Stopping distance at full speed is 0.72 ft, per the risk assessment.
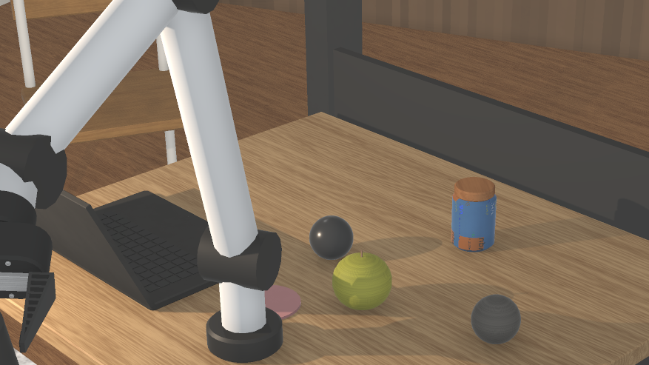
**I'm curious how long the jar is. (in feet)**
0.4

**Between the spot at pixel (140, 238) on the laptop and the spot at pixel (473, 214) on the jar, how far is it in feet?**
1.7

